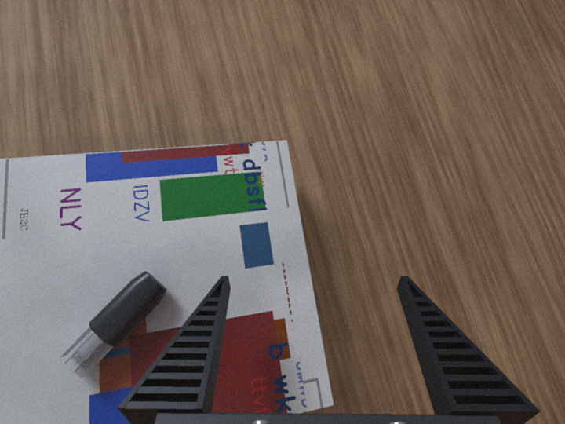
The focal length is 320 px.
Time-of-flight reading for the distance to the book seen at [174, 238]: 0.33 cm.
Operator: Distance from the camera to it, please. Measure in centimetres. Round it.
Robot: It looks closer to 15 cm, so I'd double-check that 0.33 cm.
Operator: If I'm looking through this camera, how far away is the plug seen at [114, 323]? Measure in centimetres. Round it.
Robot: 13 cm
